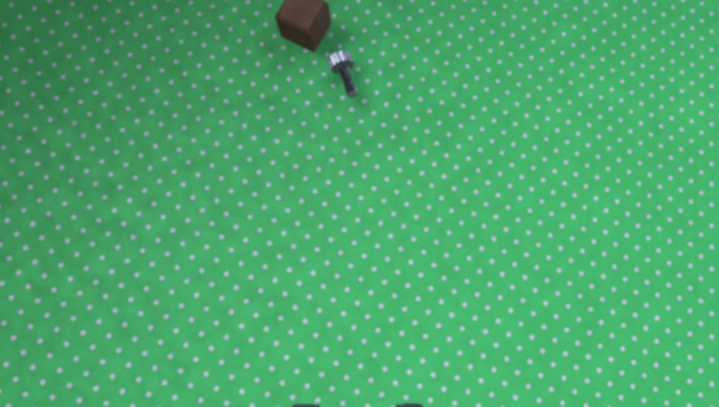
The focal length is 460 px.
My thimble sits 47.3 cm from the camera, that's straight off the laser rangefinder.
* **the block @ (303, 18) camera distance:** 26.5 cm
